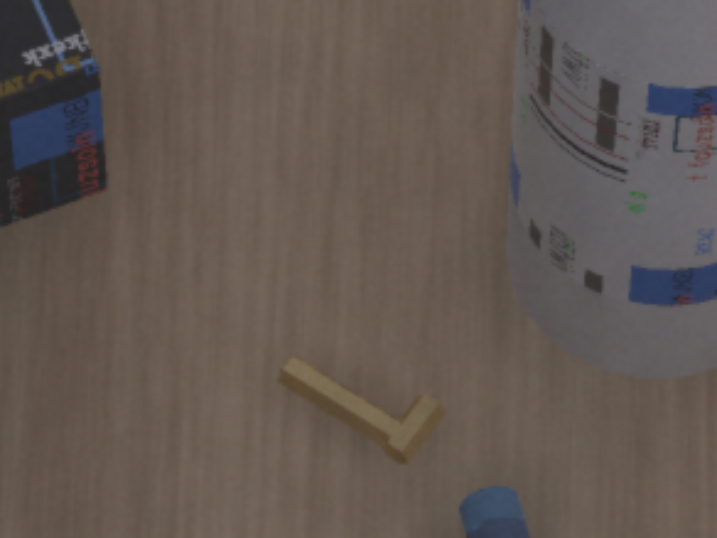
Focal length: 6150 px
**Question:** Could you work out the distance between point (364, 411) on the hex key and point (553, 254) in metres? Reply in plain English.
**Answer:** About 0.06 m apart.

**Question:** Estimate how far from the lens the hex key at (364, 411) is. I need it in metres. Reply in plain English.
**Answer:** Depth: 1.55 m.

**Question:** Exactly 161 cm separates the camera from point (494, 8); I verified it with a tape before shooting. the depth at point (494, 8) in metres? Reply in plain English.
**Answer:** You said it's 1.61 m.

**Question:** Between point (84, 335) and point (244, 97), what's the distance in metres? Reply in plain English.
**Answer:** It comes to 0.08 m.

